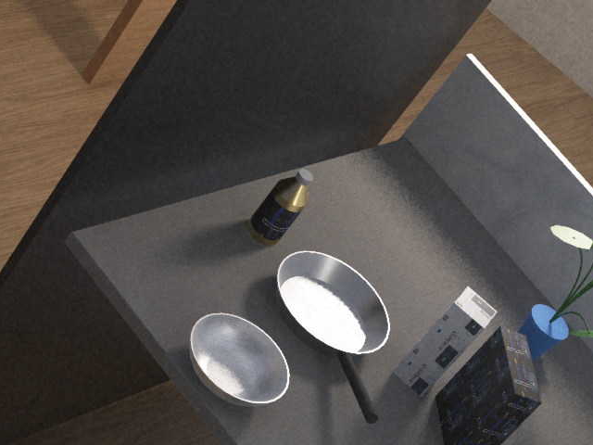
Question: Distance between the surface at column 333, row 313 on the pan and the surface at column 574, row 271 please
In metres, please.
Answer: approx. 0.63 m

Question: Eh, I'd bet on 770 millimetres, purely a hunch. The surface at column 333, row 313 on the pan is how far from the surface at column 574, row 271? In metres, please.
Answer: approx. 0.63 m

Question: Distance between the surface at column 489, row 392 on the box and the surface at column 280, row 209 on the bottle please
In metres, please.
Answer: approx. 0.51 m

